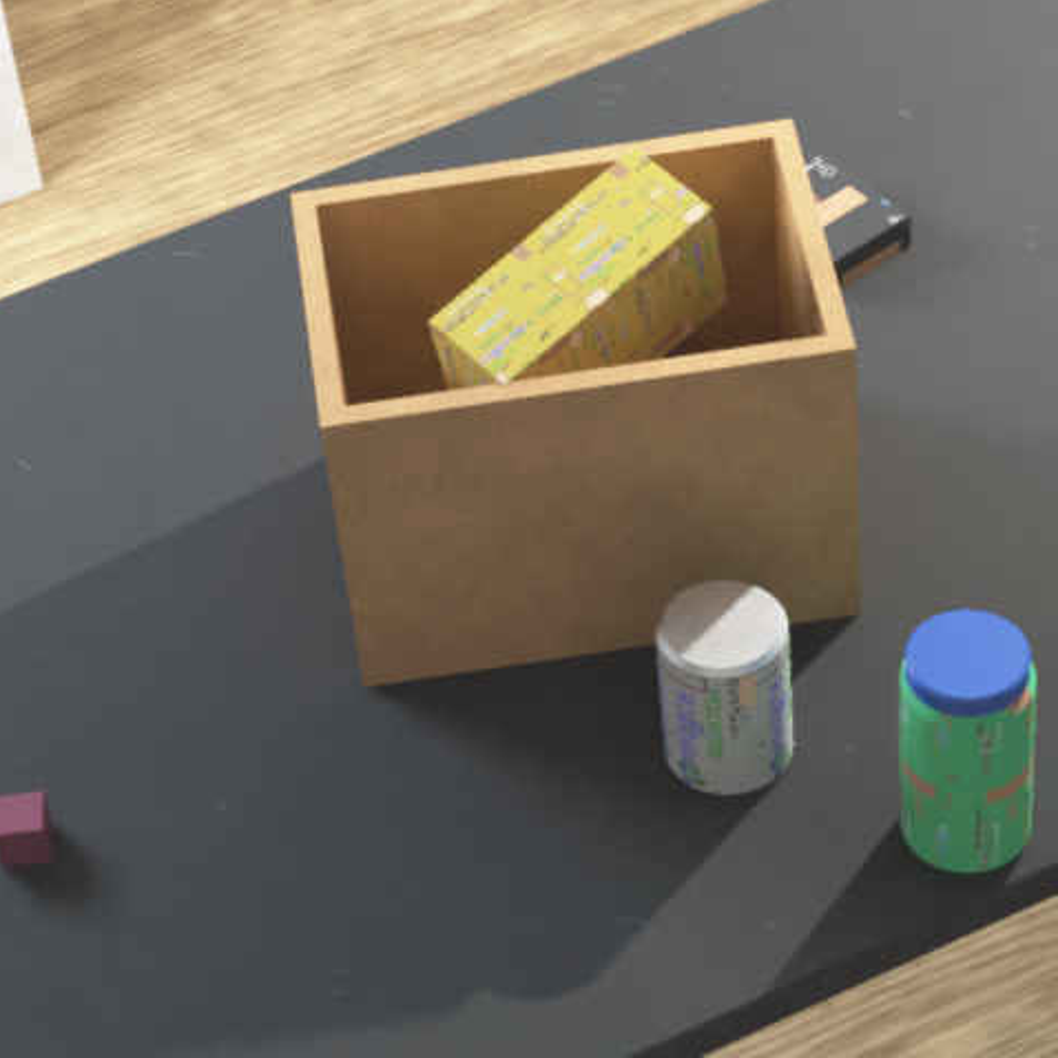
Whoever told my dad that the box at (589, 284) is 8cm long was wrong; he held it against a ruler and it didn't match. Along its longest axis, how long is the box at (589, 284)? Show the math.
Distance ≈ 207.3 cm
Edge pixels: (491, 384), (704, 204)
Size in the image = √((704 - 491)² + (384 - 204)²) = 279 px
Focal length ≈ 3690 px
Actual size = distance · size in the image / focal length = 207.3 · 279 / 3690 = 15.7 cm
